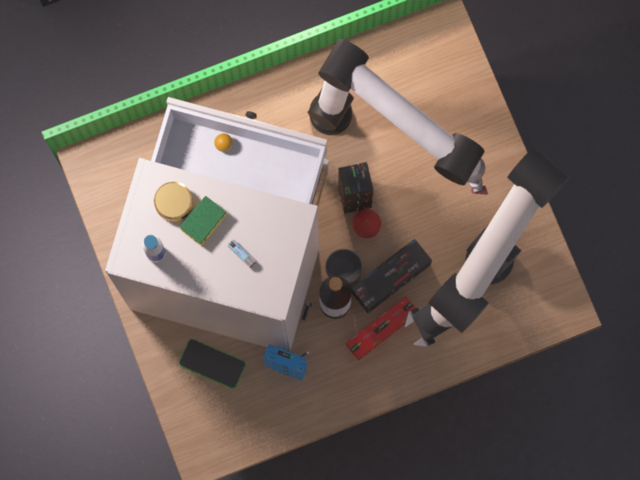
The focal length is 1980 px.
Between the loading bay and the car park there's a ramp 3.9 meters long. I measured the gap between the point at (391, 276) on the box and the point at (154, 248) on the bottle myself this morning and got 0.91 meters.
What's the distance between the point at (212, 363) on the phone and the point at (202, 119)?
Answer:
Around 0.79 meters.
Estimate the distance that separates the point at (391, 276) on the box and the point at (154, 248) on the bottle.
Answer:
0.91 meters.
